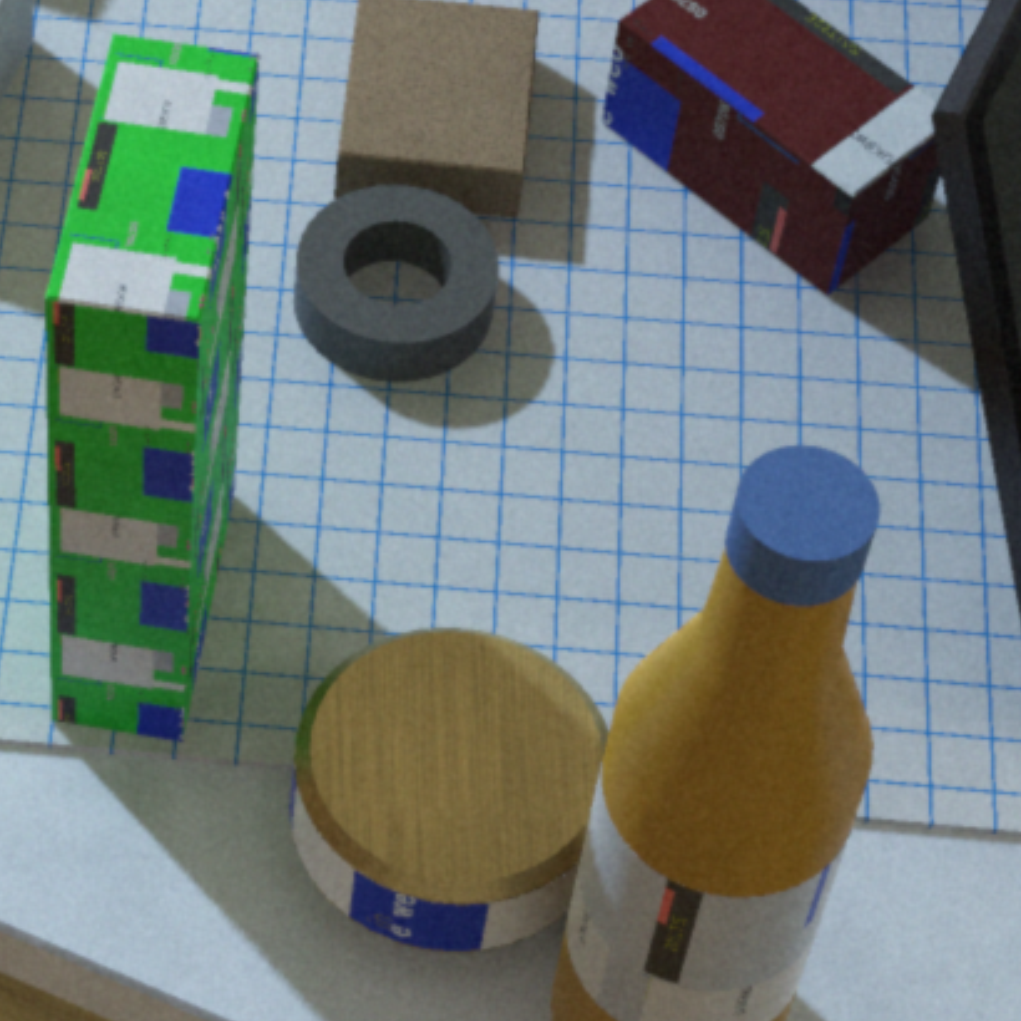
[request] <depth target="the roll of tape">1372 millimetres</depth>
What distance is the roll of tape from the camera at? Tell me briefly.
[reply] You said it's 1372 millimetres.
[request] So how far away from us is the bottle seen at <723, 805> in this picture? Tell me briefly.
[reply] The camera is 1063 millimetres from the bottle seen at <723, 805>.
